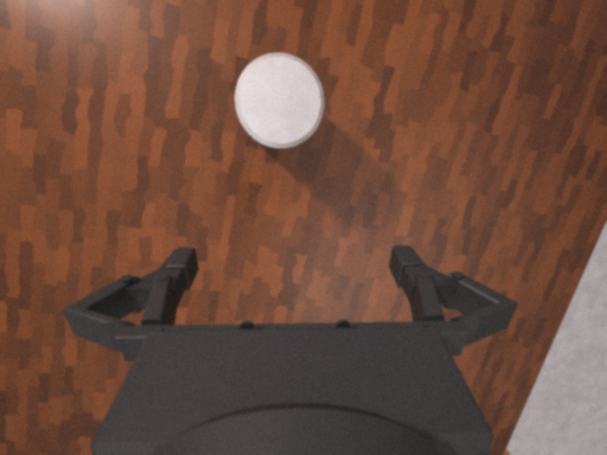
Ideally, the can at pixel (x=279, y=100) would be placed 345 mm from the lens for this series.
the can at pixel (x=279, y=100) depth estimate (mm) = 255
